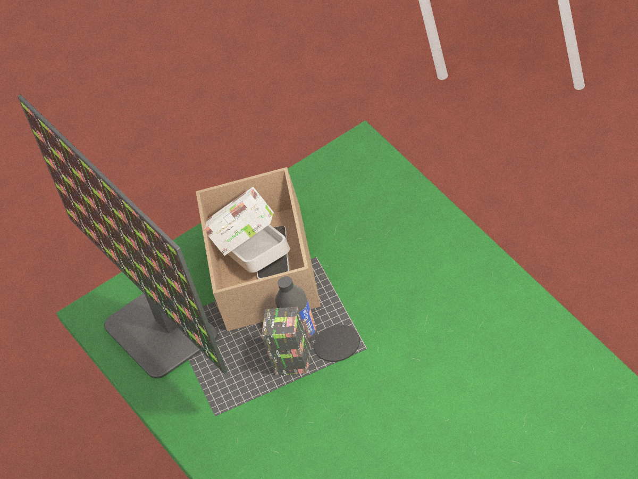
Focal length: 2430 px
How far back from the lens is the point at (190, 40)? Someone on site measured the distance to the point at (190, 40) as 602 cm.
602 cm.
